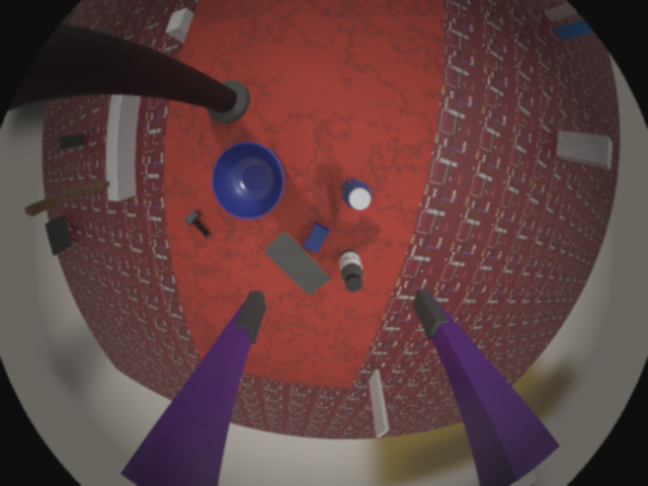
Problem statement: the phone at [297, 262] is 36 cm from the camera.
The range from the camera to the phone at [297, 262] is 36 cm.
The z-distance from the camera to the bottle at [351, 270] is 29.7 cm.
